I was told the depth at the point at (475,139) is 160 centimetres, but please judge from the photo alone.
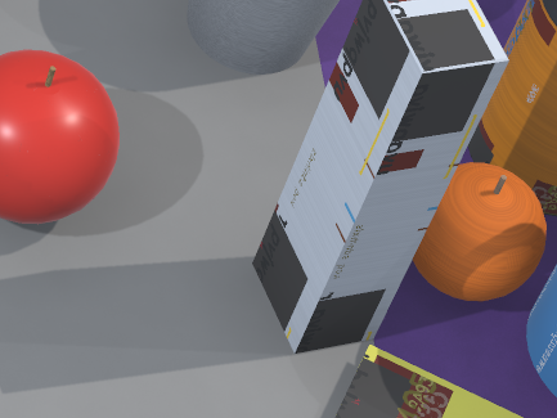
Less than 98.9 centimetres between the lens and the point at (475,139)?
No.
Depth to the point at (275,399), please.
~121.2 centimetres.
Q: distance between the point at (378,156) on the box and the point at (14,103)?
~15.7 centimetres.
